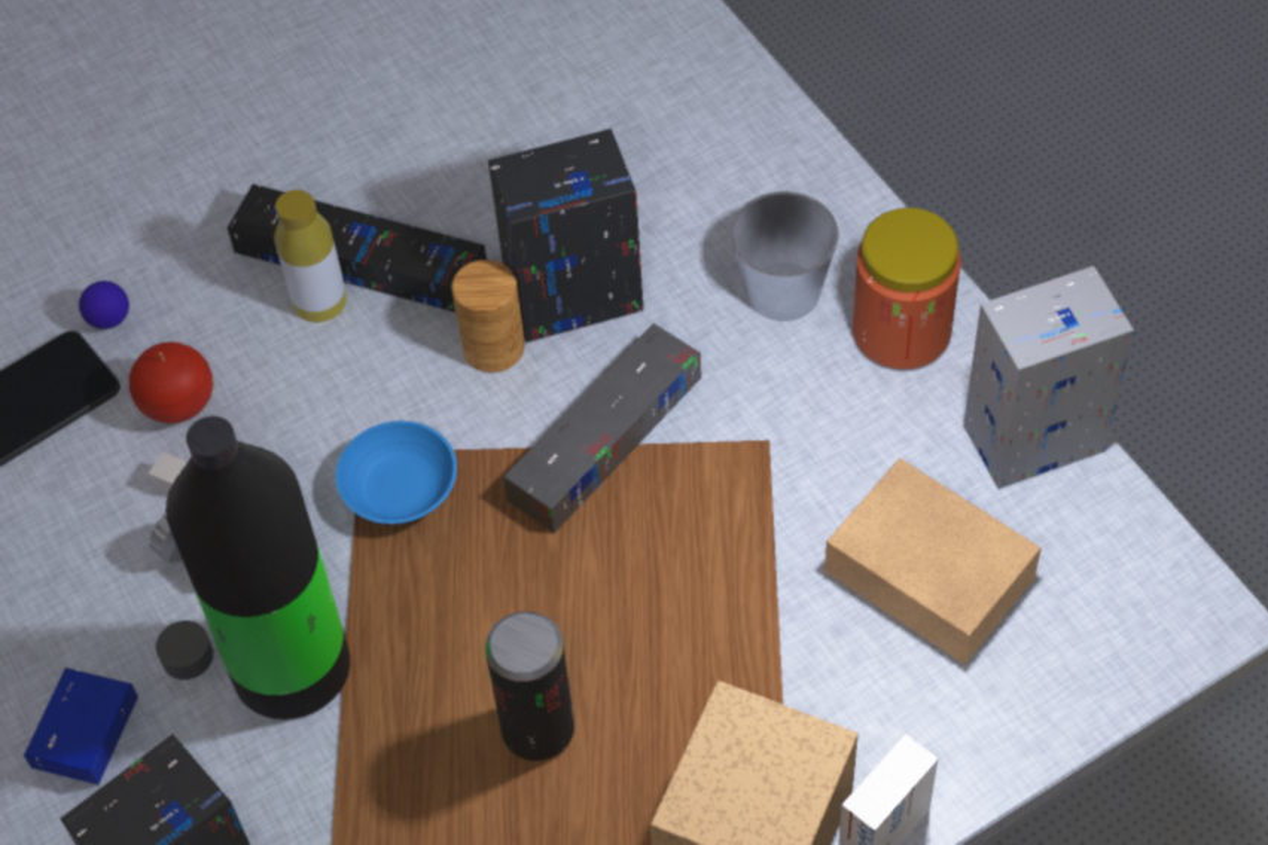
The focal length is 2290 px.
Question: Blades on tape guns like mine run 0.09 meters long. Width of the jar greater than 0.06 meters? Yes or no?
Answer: yes

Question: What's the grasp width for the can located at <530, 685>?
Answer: 0.05 meters

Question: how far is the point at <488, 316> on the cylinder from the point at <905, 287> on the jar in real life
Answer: 0.32 meters

